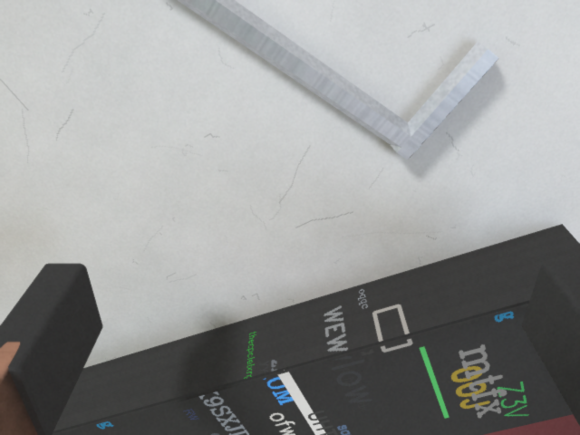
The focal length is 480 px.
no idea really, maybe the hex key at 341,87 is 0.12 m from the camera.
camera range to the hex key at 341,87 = 0.11 m
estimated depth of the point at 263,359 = 0.141 m
